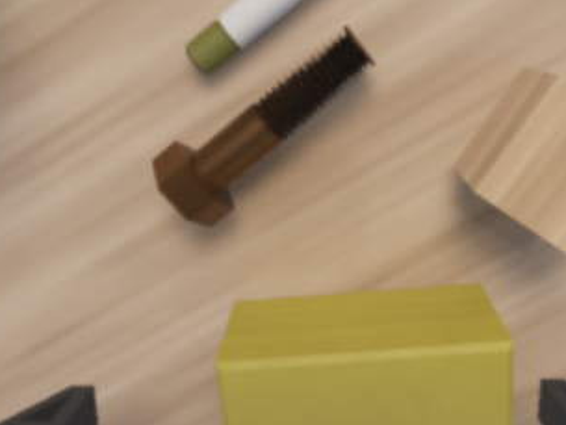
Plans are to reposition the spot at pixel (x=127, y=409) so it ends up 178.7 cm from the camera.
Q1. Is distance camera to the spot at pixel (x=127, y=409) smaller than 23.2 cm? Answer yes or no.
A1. yes

